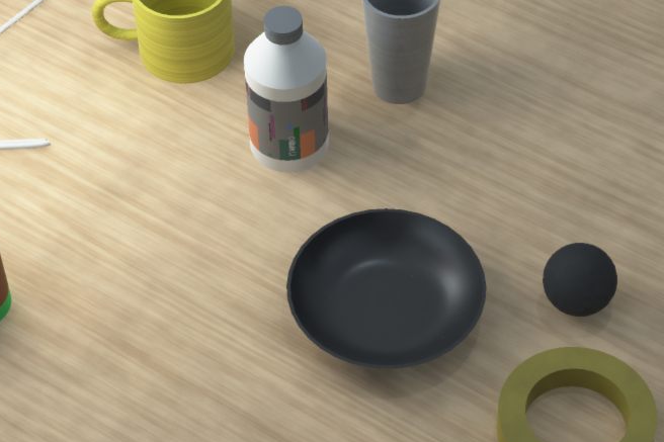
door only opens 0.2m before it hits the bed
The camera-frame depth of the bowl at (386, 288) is 1.43m.
